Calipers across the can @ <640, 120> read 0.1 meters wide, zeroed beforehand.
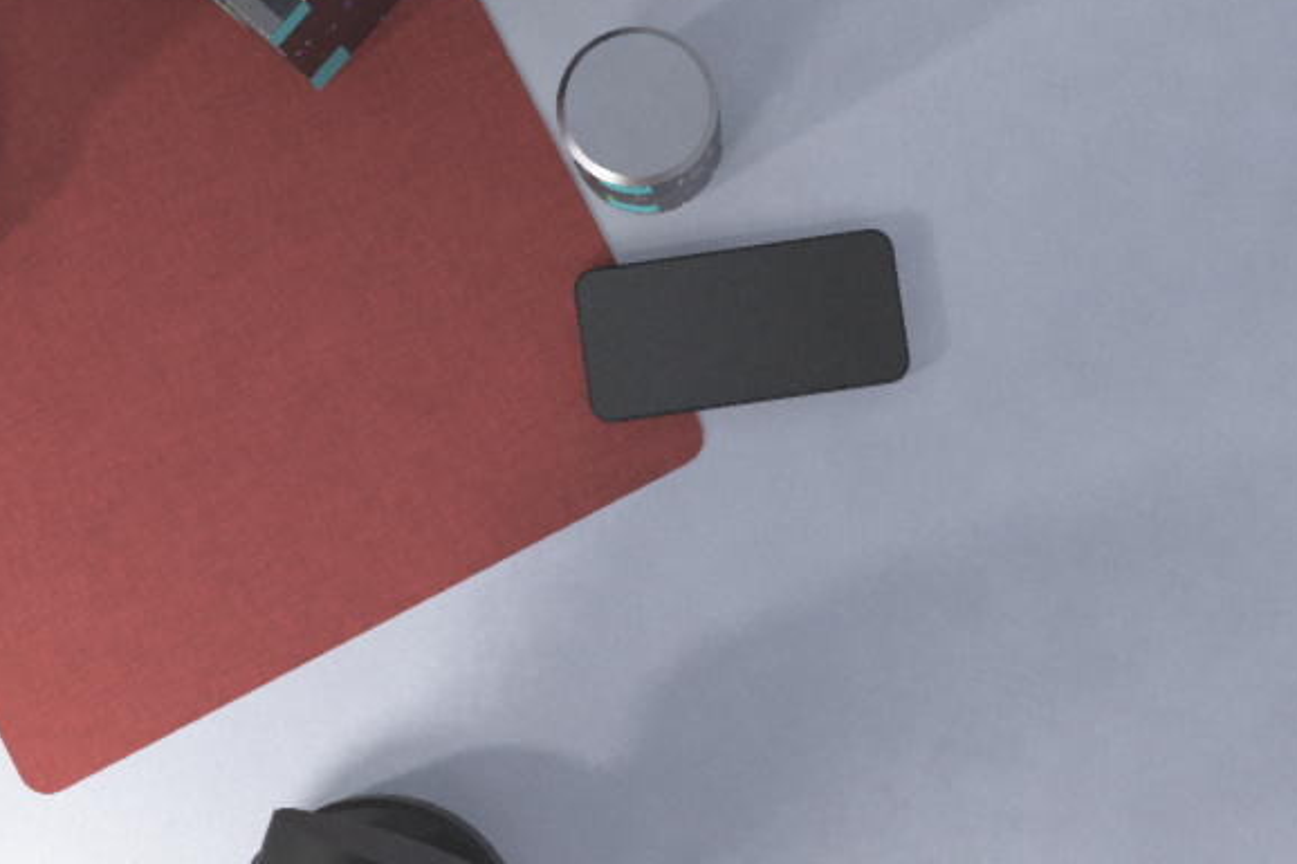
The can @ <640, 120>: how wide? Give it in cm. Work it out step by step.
Real span ≈ 10.0 cm (given)
There's nothing to calculate: the width is 10.0 cm.
